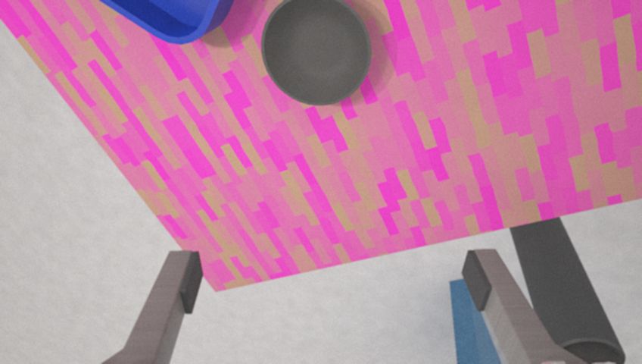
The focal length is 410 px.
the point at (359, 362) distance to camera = 209 cm
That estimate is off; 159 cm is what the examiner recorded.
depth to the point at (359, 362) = 159 cm
